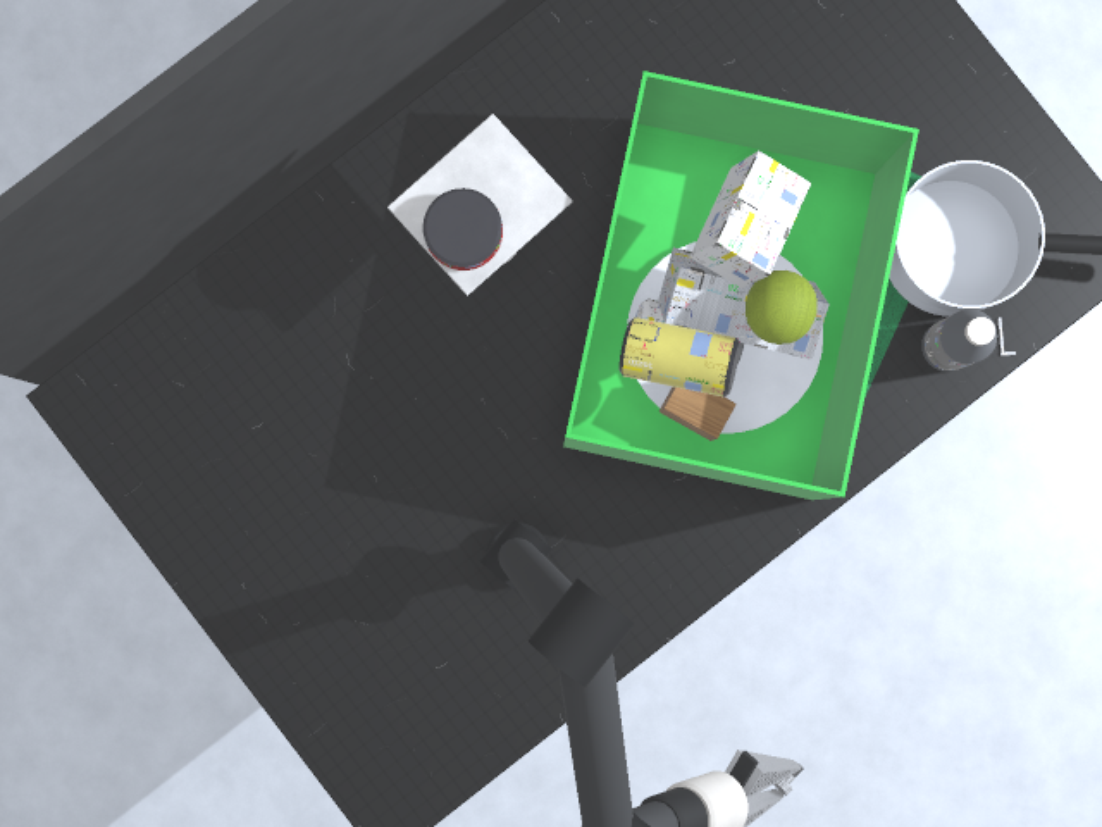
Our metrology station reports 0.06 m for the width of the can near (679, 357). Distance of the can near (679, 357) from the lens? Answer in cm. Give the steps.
True size ≈ 6.0 cm (as stated)
Edge pixels: (673, 385), (685, 327)
Apparent size = √((685 - 673)² + (385 - 327)²) = 59 px
Focal length ≈ 1730 px
Depth = focal length · true size / apparent size = 1730 · 6.0 / 59 = 175.9 cm
